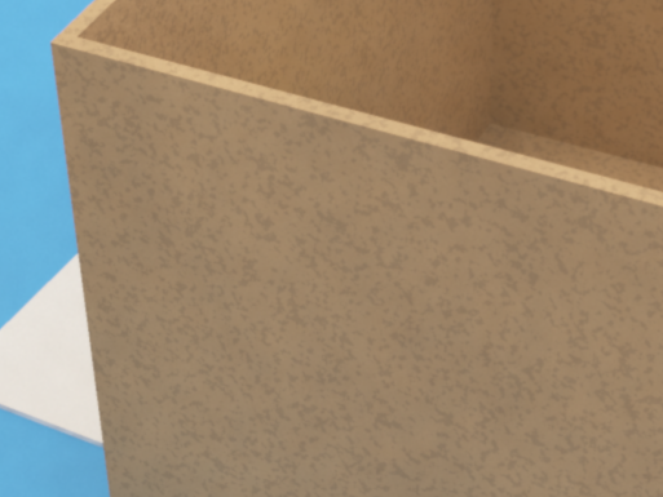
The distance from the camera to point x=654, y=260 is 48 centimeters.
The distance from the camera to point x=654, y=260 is 48 centimeters.
